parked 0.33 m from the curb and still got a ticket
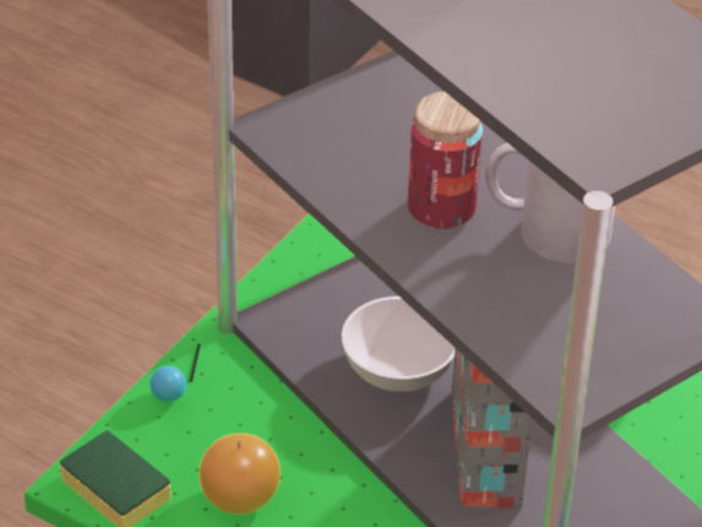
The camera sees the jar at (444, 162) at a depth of 1.88 m.
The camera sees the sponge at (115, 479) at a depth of 2.03 m.
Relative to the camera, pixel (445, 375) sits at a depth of 2.16 m.
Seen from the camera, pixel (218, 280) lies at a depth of 2.17 m.
